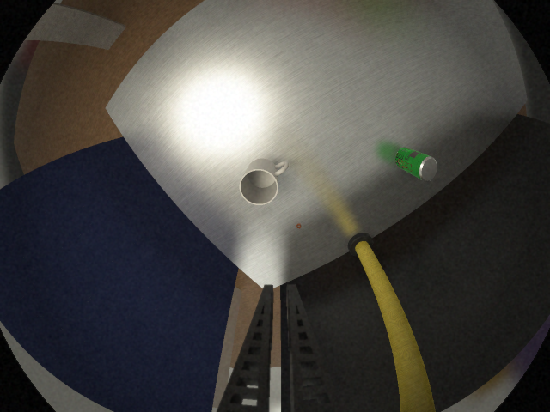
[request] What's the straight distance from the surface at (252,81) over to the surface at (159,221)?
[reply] roughly 63 cm
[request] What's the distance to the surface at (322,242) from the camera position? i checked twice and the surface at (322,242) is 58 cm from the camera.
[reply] 58 cm
